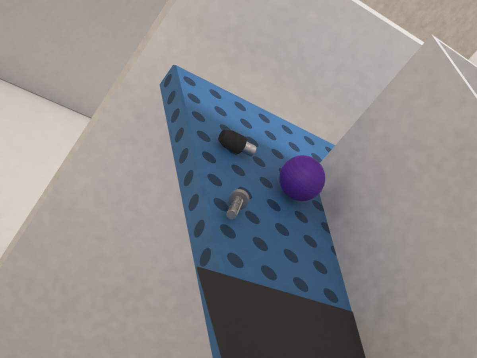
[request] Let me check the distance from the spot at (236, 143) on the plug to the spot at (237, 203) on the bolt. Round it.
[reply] 4 inches
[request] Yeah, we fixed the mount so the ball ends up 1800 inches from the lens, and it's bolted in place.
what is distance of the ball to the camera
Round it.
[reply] That 1800 inches doesn't fit this picture. I'd estimate 24 inches.
